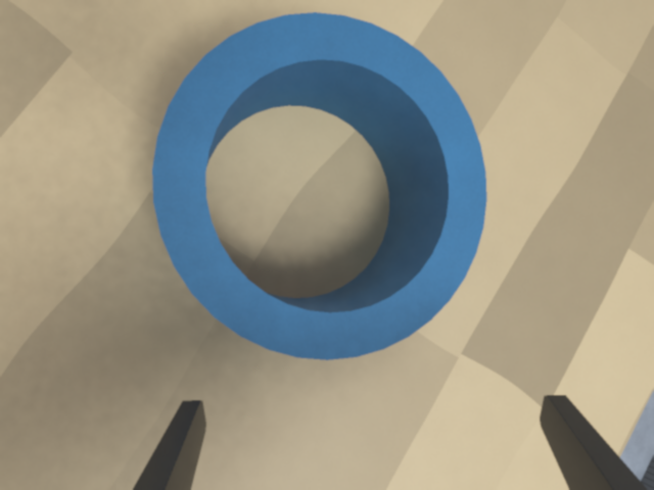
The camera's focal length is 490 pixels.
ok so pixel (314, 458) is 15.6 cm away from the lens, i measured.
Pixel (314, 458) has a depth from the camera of 15.6 cm.
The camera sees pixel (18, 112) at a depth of 13.4 cm.
